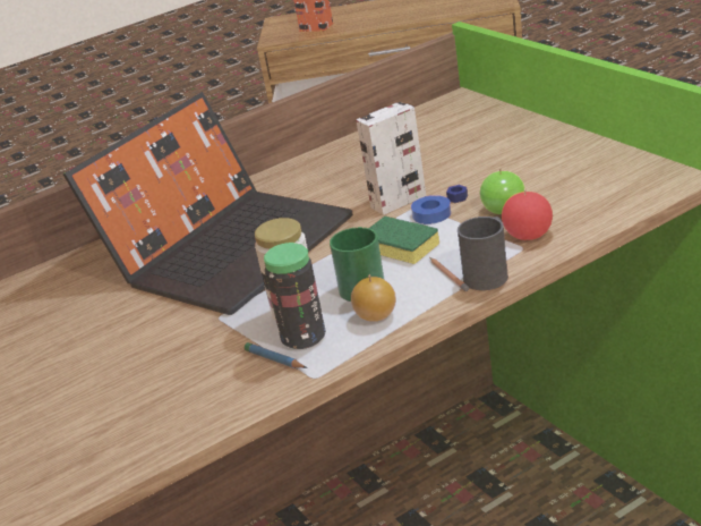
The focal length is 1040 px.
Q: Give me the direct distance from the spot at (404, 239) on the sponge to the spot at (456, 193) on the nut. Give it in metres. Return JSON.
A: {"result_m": 0.18}
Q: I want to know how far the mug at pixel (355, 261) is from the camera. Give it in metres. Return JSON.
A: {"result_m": 1.5}
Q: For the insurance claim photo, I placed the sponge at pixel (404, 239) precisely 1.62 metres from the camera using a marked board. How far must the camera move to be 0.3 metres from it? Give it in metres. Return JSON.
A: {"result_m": 1.32}
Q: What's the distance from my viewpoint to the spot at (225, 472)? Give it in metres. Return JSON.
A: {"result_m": 2.23}
